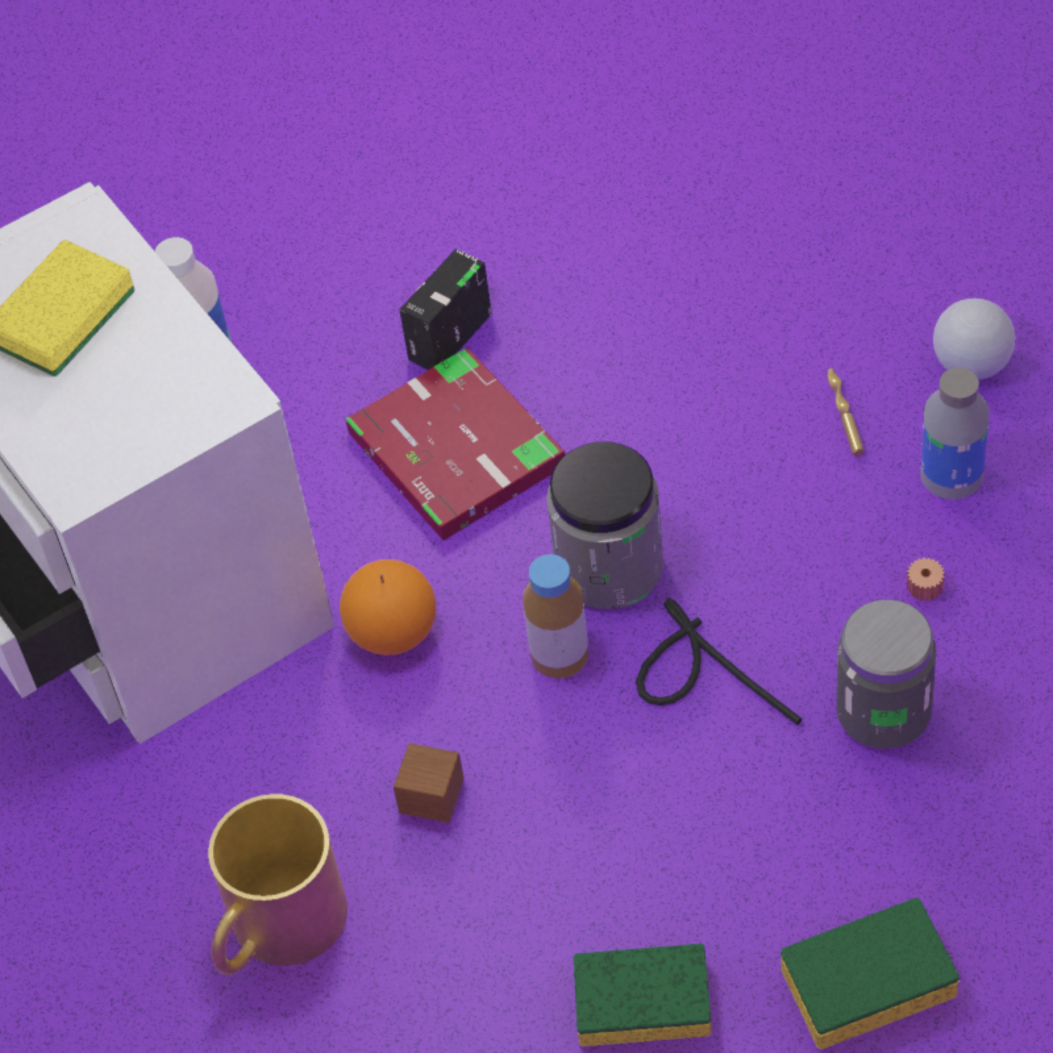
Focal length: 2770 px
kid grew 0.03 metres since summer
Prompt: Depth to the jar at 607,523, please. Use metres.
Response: 2.07 metres

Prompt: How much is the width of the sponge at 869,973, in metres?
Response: 0.08 metres

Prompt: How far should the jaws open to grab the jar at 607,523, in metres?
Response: 0.08 metres

